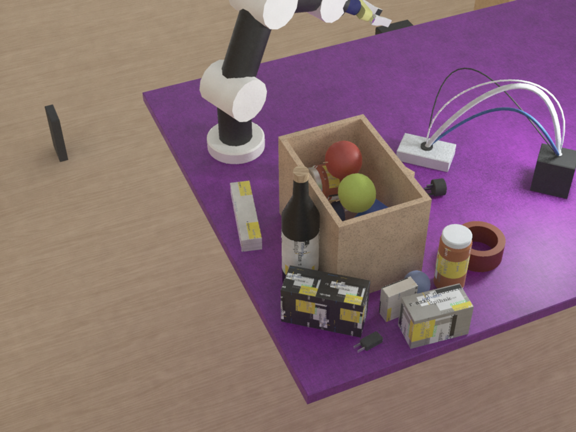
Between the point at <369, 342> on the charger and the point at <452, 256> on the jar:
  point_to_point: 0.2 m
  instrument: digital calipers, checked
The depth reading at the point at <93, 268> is 2.71 m.
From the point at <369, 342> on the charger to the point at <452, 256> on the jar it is 0.2 m.
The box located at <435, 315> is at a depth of 1.47 m.
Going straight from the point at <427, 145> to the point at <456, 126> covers 0.07 m.
